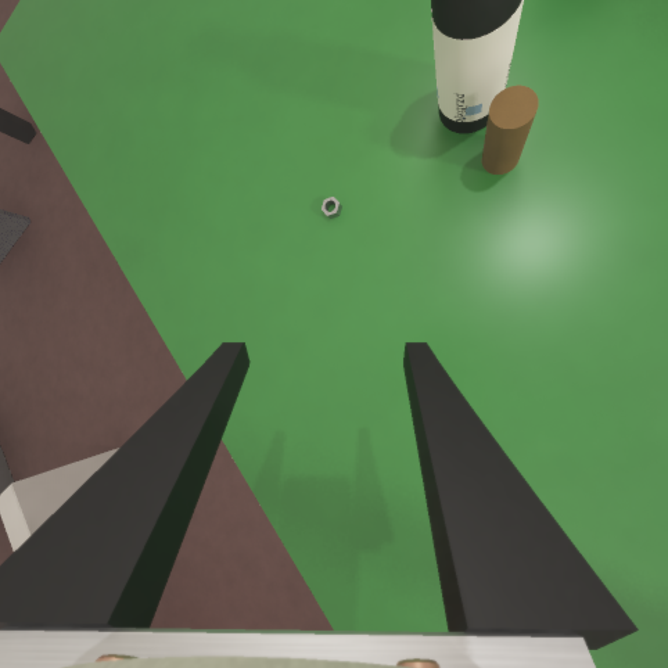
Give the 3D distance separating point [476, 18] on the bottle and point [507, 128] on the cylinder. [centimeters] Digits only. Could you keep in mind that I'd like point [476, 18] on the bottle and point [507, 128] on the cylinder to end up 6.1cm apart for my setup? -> 5.9
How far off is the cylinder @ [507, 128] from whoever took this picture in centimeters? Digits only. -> 18.2
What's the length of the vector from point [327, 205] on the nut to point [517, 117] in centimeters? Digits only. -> 16.1
